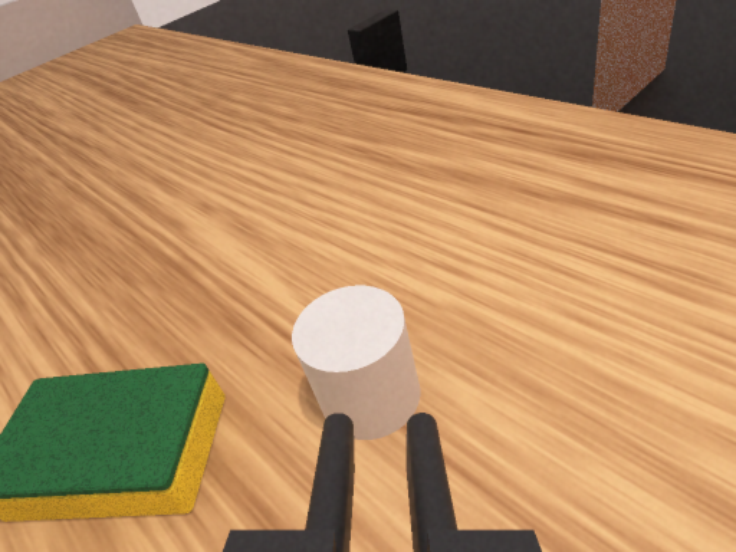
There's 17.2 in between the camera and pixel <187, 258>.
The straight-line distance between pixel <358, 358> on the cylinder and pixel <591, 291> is 6.4 in.
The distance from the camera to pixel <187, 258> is 17.2 in.
